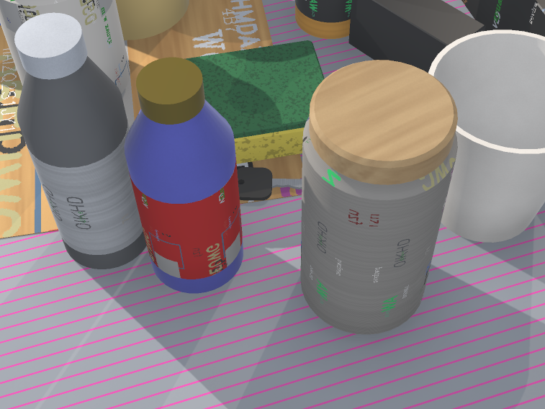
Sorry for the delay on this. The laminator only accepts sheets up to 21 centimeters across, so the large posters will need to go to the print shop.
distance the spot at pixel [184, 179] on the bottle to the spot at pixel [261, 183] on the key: 12.6 centimeters
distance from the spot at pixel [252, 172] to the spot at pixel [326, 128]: 17.1 centimeters
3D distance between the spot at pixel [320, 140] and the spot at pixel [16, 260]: 22.5 centimeters
